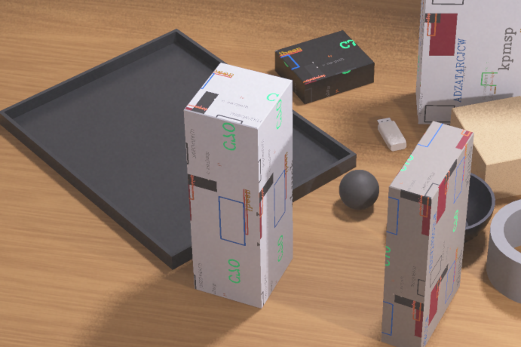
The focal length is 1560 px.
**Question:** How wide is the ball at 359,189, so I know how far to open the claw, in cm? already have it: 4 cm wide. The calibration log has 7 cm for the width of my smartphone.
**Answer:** 4 cm wide.

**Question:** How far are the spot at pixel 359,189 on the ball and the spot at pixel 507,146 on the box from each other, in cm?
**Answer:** It comes to 16 cm.

